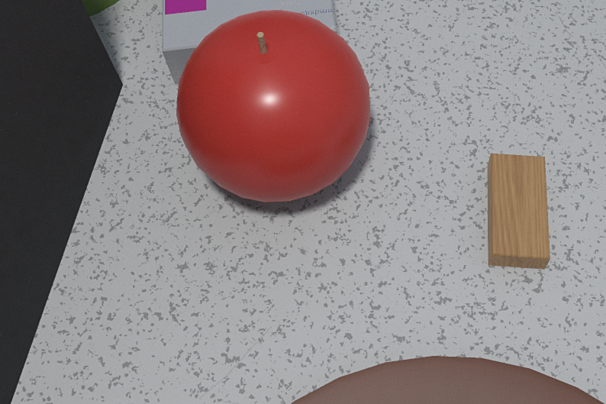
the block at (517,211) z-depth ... 12.4 in.
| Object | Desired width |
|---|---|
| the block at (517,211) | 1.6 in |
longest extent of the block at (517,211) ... 1.9 in.
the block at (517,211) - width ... 1 in.
